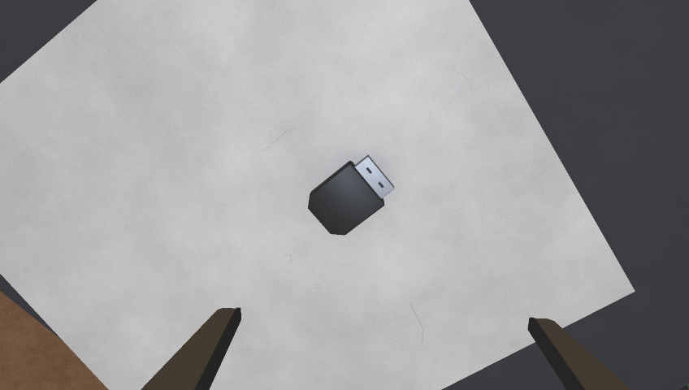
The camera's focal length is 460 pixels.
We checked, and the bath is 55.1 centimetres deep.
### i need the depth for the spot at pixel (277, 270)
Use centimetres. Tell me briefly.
Looks like 26.7 centimetres.

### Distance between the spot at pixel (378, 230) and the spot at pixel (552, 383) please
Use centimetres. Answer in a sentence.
My estimate is 14.5 centimetres.

